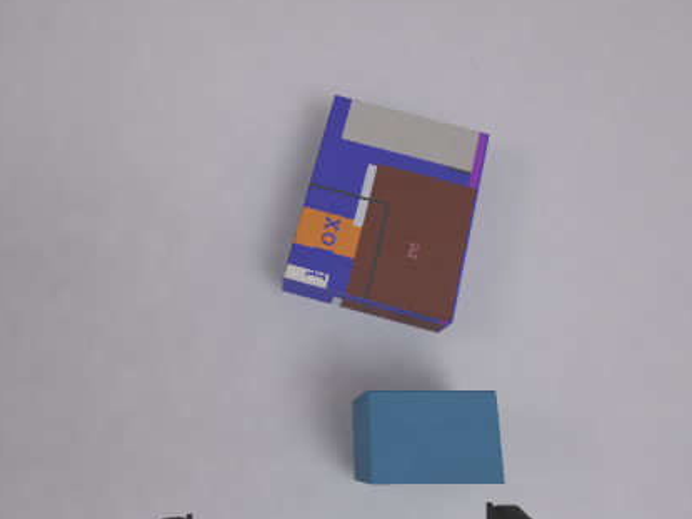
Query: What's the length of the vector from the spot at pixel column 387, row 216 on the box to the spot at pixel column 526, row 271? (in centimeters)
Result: 7.4 cm
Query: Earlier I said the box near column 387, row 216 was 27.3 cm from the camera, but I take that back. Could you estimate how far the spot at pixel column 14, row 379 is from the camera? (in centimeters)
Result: 25.6 cm
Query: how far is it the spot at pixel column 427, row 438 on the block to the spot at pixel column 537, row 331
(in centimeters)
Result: 9 cm
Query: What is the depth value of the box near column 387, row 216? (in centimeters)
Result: 27.1 cm
